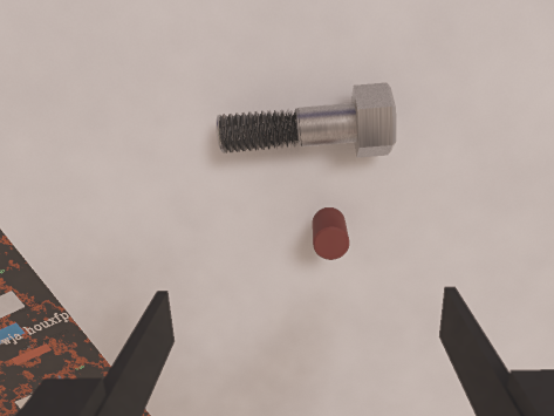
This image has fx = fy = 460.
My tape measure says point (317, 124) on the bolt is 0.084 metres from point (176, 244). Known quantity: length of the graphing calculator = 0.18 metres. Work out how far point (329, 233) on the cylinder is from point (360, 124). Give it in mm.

42 millimeters

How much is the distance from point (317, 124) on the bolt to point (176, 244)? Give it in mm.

Straight line: 84 millimeters.

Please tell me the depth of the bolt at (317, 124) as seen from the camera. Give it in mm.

The camera is 162 millimeters from the bolt at (317, 124).

